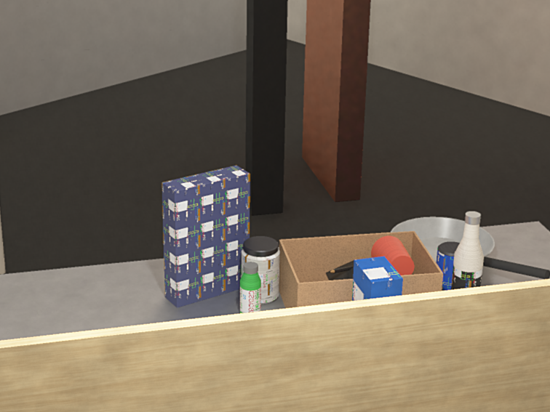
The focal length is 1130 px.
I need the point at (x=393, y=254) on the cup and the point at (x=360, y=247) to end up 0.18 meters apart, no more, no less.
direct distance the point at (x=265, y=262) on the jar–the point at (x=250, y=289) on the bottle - 0.08 meters
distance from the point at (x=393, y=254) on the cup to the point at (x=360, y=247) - 0.14 meters
